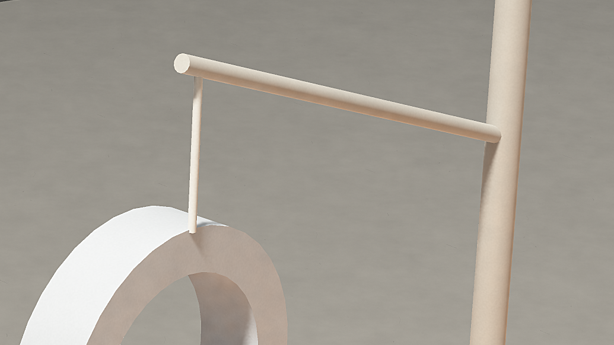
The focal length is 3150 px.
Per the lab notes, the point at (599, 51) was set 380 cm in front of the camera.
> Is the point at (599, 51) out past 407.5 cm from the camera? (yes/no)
no
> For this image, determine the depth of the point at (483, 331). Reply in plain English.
The distance from the camera to the point at (483, 331) is 96.2 cm.
